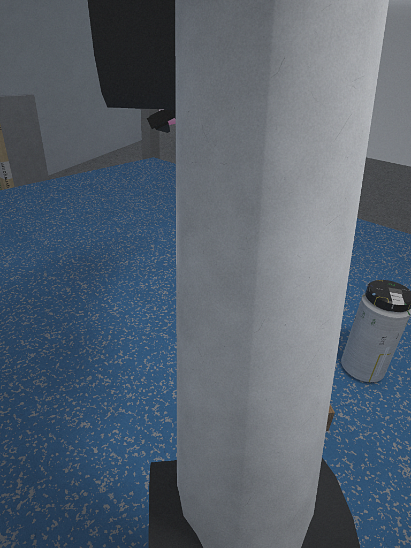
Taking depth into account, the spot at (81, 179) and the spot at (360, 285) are 944 mm apart.
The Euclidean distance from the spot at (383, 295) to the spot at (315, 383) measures 360 mm.
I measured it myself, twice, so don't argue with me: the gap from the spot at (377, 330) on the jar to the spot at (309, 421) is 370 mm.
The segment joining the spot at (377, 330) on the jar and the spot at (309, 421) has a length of 370 mm.
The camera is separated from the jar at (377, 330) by 490 mm.
